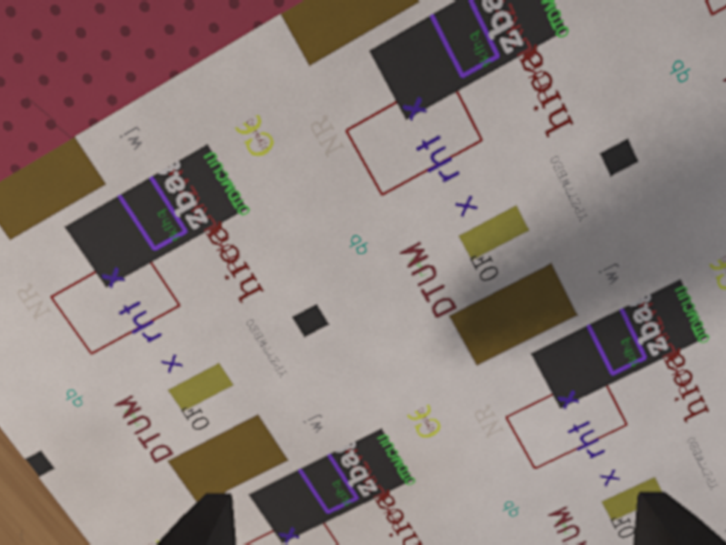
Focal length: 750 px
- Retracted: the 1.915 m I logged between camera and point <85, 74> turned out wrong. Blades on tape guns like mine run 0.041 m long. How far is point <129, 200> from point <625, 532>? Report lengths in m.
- 0.186 m
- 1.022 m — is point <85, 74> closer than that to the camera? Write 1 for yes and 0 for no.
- 1
